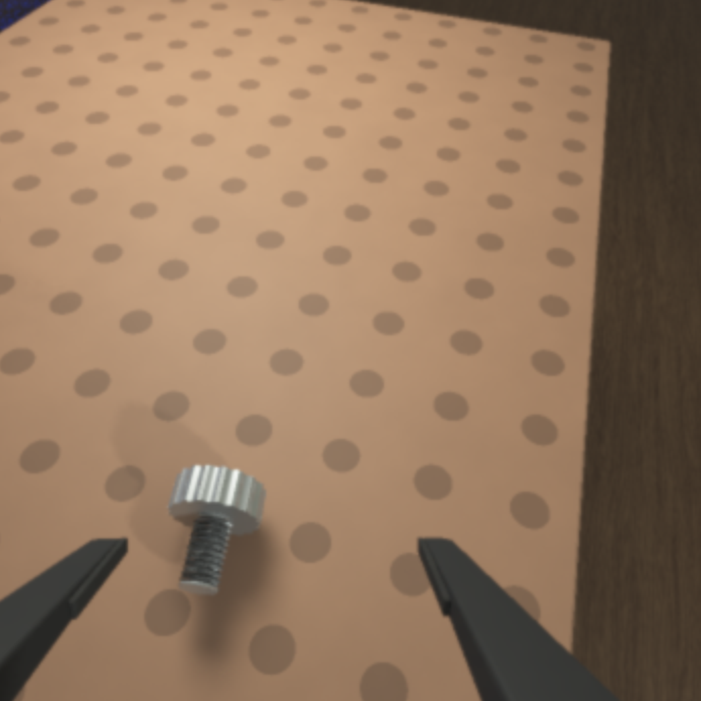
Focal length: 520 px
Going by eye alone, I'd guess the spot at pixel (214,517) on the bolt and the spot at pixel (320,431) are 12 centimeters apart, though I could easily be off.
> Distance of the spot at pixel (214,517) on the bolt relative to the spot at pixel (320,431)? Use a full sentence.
Going straight from the spot at pixel (214,517) on the bolt to the spot at pixel (320,431) covers 9.2 centimeters.
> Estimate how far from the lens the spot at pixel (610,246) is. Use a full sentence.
The range from the camera to the spot at pixel (610,246) is 170.6 centimeters.
